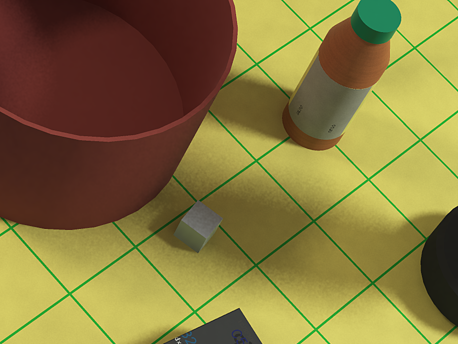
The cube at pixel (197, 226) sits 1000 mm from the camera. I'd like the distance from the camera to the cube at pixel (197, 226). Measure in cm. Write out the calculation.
Distance = 100.0 cm (your figure)
There's nothing to calculate: the depth is 100.0 cm.
